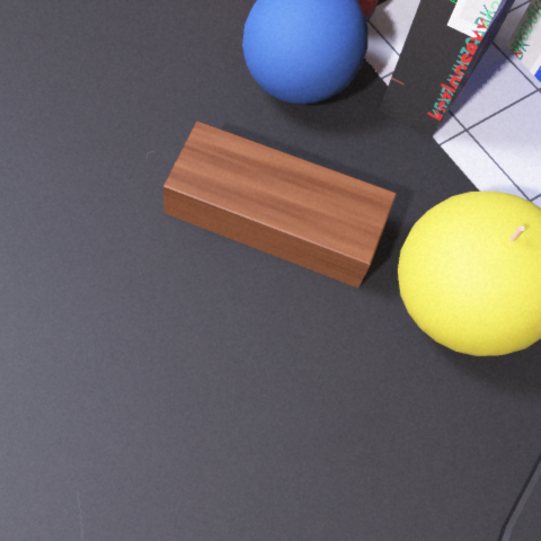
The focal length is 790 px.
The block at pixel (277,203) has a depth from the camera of 39 cm.
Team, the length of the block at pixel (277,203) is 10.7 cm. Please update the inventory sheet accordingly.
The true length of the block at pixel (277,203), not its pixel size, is 10.7 cm.
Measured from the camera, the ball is 39.5 cm away.
